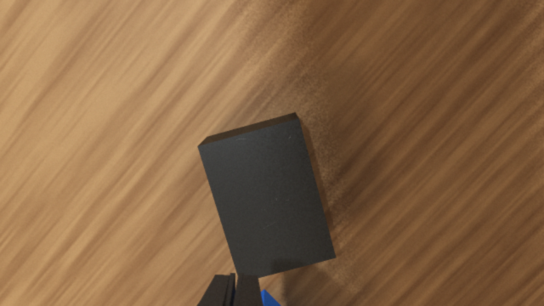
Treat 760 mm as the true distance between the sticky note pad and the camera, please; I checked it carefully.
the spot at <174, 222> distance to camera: 233 mm.
